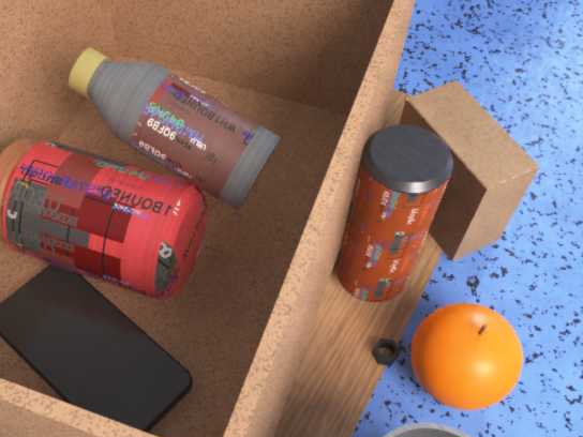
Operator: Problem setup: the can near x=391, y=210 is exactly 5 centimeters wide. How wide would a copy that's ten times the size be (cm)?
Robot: 50 centimeters
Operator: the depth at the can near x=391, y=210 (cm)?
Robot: Approximately 41 centimeters
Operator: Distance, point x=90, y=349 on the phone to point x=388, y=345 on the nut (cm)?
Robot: Approximately 20 centimeters
